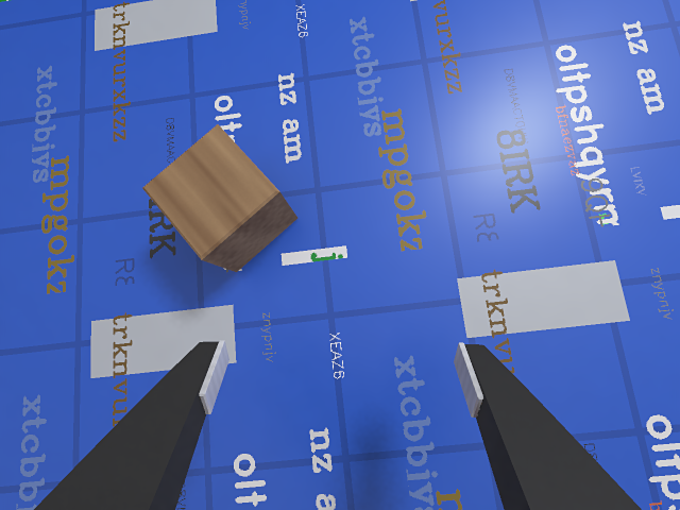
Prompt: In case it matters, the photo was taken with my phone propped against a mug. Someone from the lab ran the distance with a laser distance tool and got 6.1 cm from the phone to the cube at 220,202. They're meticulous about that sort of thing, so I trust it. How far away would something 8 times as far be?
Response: 48.8 cm

